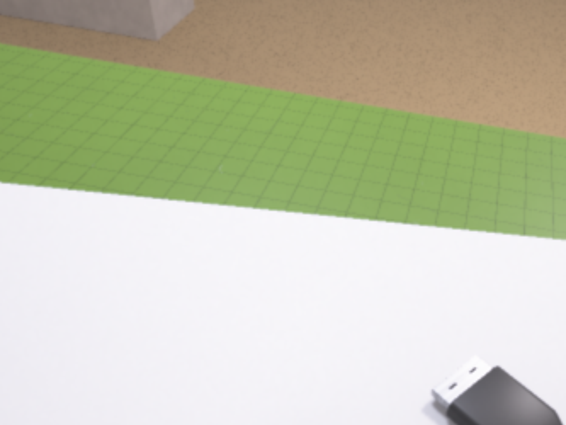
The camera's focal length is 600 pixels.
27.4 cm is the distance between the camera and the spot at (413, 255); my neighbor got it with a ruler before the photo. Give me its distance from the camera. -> 27.4 cm
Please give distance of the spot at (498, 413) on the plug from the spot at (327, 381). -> 6.5 cm
